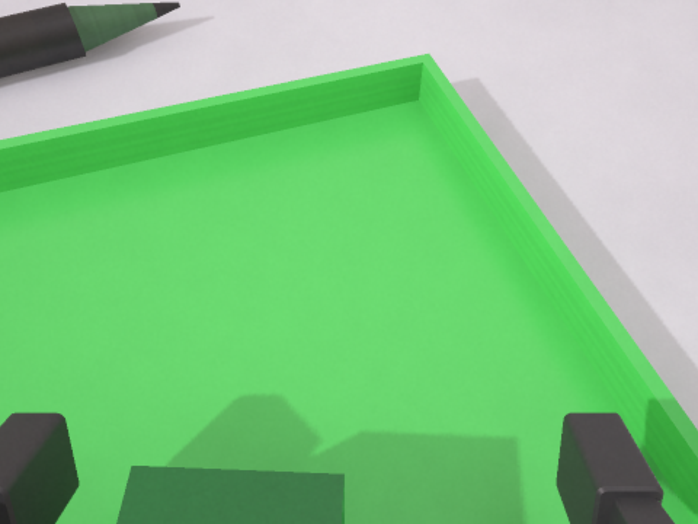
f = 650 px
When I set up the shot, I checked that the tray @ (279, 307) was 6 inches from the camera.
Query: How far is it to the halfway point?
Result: Going by the figure you gave, it's 3 inches.
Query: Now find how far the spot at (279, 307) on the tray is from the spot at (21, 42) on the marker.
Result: I get 4.7 inches.
